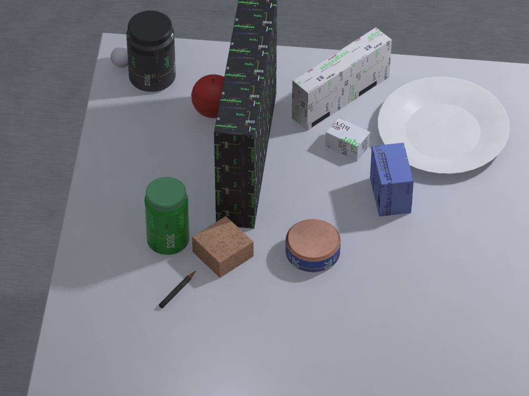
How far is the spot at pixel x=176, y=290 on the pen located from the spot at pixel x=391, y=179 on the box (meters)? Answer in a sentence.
The distance is about 0.38m.
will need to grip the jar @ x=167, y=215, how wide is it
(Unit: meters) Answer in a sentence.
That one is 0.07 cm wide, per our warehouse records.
0.07 cm can't be right. It looks like about 0.07m.
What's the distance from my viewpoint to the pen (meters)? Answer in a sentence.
The pen sits about 3.47m away.
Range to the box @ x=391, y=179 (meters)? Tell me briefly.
3.52m or so.
